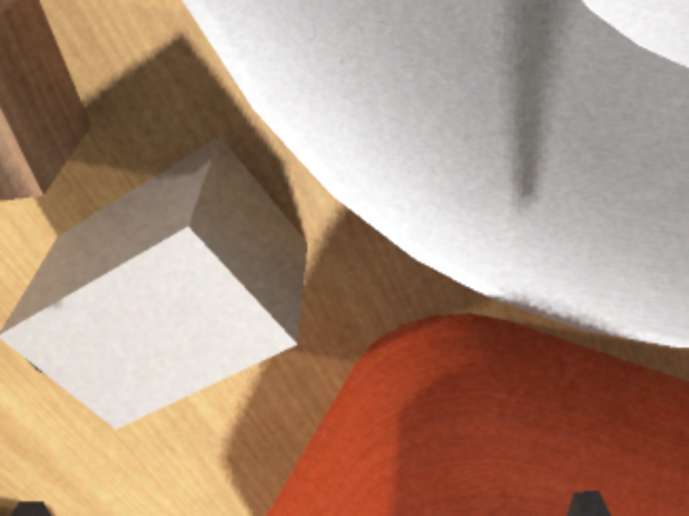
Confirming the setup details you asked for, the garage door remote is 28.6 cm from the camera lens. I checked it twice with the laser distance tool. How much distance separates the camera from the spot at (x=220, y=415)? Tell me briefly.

Maybe 20.4 cm.

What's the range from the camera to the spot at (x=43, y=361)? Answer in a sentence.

The depth is 14.4 cm.

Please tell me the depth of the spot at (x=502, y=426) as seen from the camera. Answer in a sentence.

That's 15 cm.

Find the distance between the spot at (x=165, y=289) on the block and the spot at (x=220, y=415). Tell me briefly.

8.3 cm

